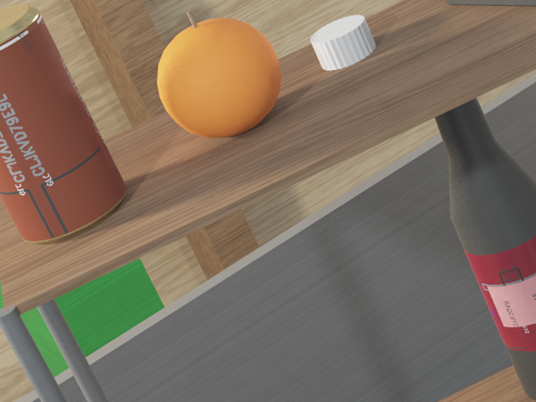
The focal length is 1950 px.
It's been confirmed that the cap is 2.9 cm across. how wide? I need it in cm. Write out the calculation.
True size = 2.9 cm (as stated)
So the width is 2.9 cm.
